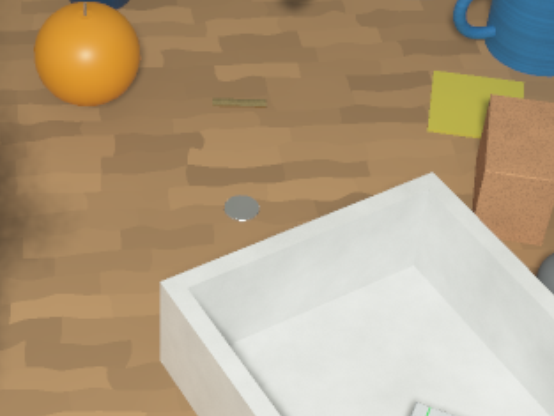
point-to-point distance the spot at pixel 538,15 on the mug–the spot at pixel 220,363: 0.429 meters
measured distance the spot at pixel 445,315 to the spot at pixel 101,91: 0.299 meters
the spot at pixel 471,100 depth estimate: 1.044 meters
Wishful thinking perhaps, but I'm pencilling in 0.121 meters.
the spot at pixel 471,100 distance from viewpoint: 1.044 meters
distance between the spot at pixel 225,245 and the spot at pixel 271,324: 0.08 meters
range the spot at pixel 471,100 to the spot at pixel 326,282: 0.244 meters
